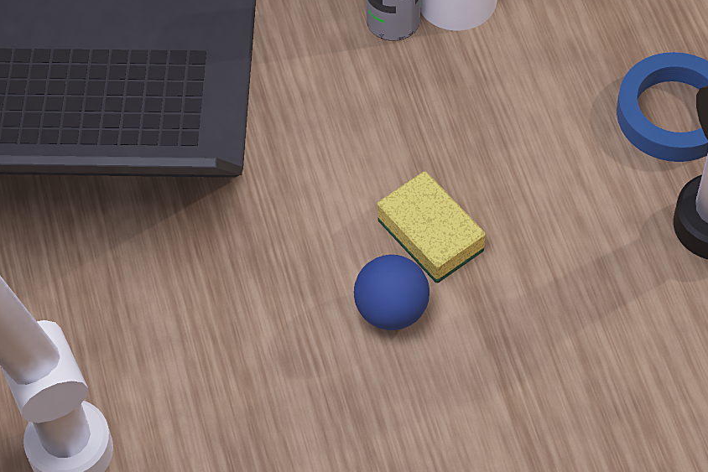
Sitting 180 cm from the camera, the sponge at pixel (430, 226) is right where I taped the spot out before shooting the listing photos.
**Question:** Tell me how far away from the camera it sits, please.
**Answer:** 180 cm

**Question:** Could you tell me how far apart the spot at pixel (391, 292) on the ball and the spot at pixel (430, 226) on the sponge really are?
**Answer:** 11 cm

